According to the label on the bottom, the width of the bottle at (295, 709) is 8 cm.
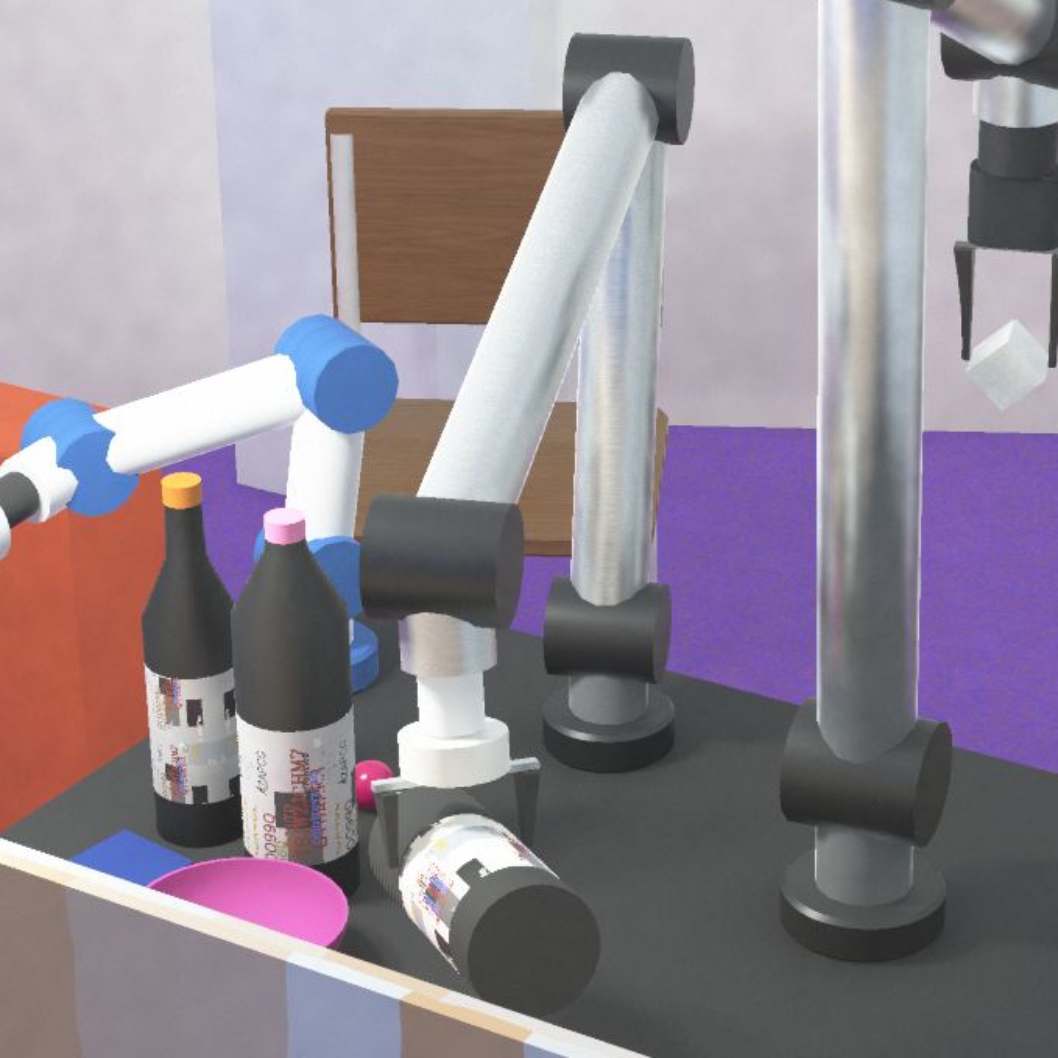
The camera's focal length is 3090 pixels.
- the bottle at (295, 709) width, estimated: 8 cm
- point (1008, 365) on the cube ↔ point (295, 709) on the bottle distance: 59 cm
